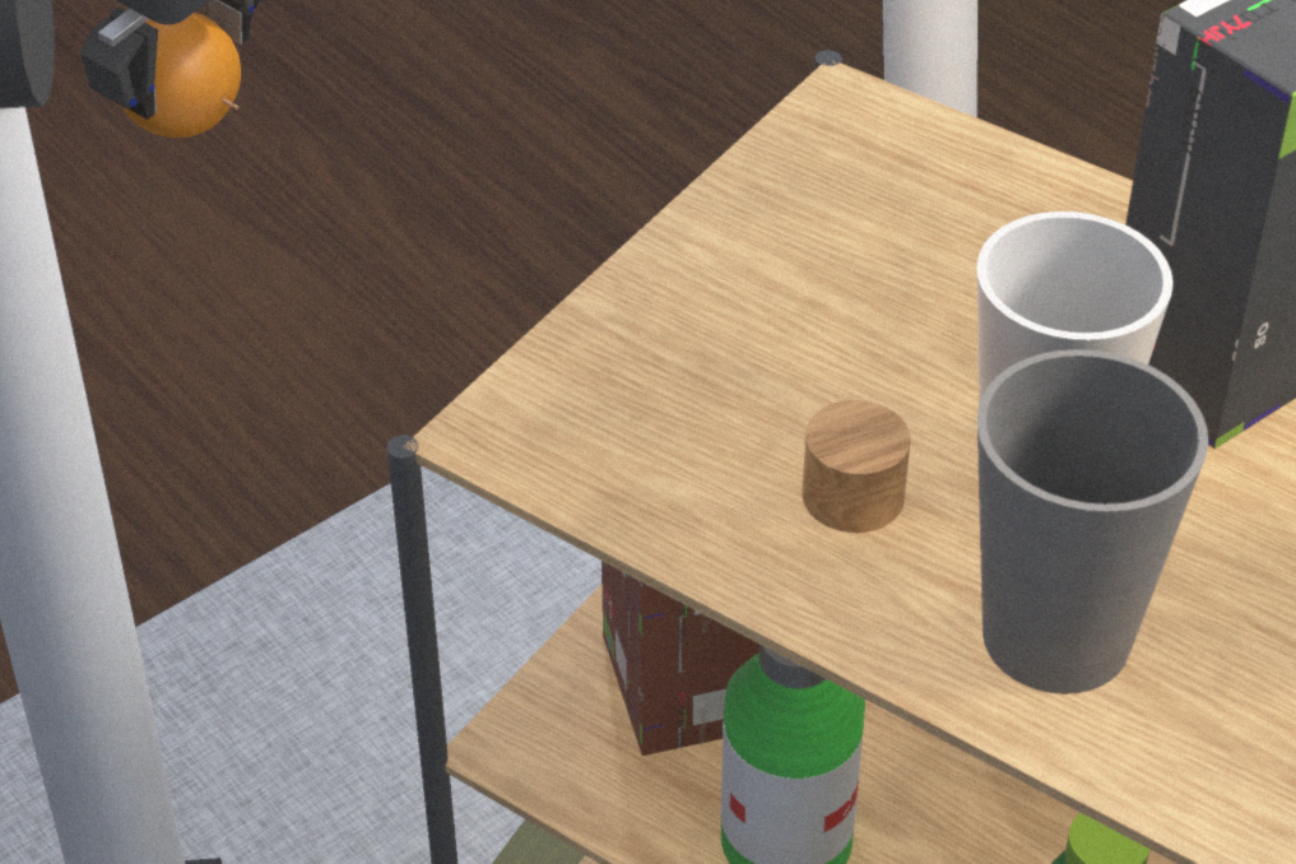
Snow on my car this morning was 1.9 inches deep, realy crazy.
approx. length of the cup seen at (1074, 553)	4.6 inches
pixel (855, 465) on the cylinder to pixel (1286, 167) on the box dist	7.2 inches
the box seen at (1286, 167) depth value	33.3 inches
